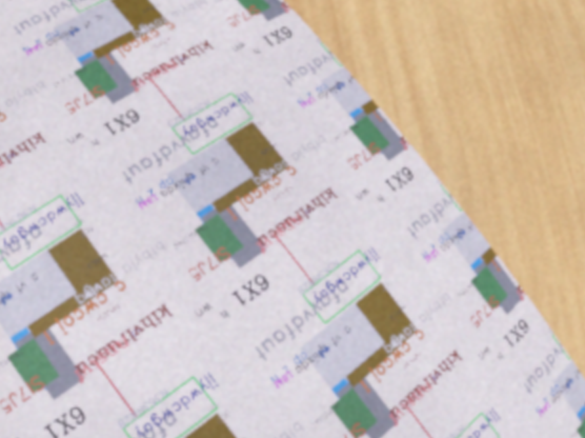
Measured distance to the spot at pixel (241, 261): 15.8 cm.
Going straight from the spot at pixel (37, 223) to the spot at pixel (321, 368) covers 7.6 cm.
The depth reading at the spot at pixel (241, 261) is 15.8 cm.
